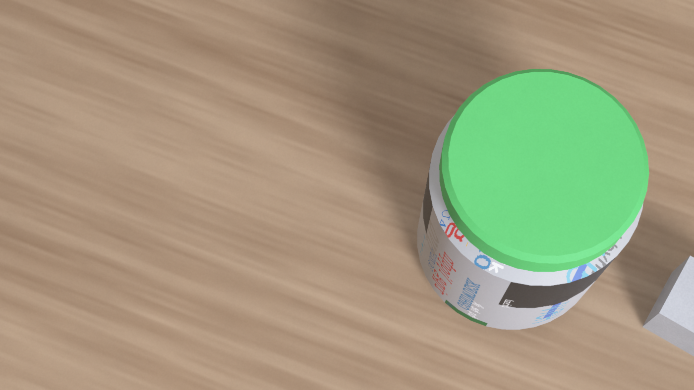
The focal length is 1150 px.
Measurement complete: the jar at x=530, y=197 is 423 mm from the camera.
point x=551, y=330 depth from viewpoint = 524 mm
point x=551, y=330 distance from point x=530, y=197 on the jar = 121 mm
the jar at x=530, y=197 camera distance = 423 mm
